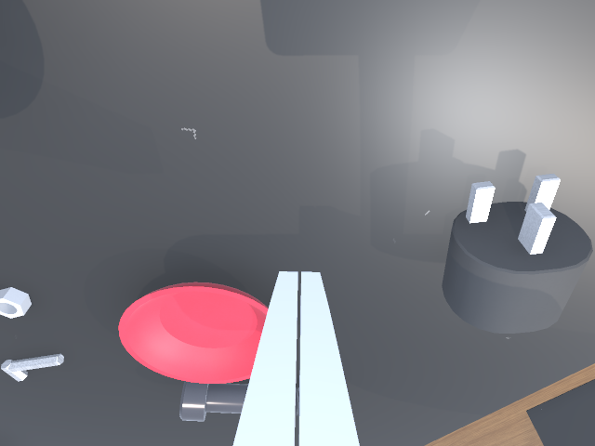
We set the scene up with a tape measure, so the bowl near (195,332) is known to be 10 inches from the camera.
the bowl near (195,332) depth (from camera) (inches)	10
